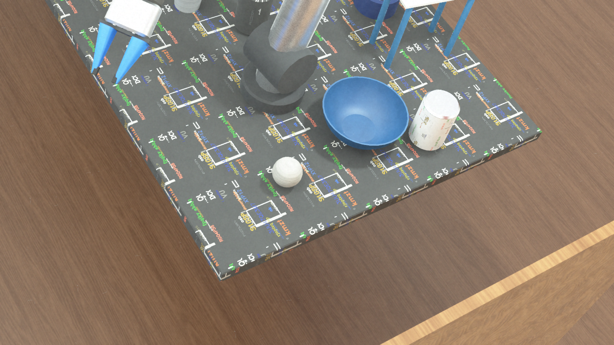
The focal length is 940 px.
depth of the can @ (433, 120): 181 cm
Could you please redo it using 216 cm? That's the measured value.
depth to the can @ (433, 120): 216 cm
